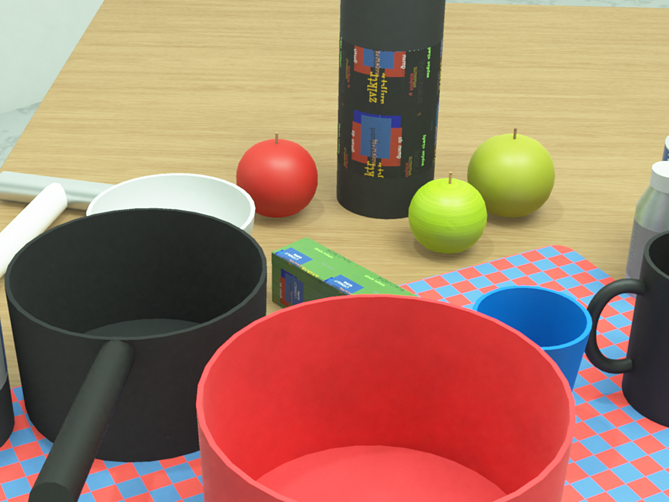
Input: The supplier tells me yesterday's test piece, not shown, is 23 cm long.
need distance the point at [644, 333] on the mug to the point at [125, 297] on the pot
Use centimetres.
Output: I'd say 37.2 cm.
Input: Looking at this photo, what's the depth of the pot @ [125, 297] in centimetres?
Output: 88.2 cm from the camera.
